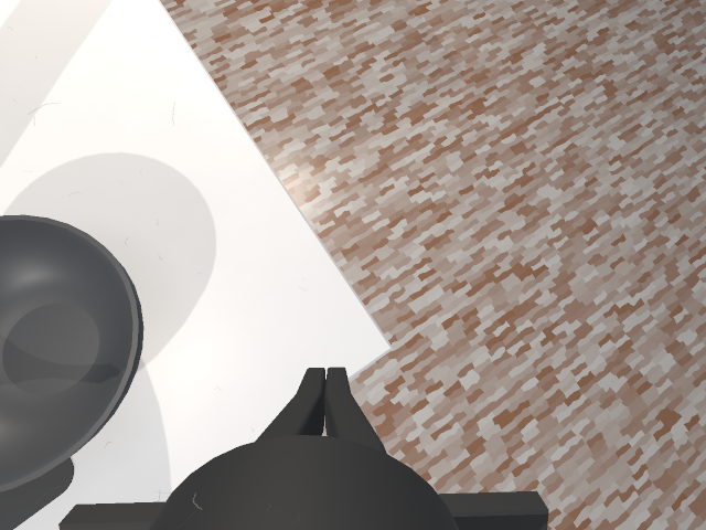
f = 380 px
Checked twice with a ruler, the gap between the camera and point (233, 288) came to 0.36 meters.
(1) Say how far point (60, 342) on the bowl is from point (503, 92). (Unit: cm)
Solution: approximately 158.2 cm
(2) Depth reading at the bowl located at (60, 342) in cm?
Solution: approximately 32.9 cm
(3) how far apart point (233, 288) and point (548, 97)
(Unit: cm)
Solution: approximately 156.4 cm
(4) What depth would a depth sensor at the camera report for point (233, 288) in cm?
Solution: 36 cm
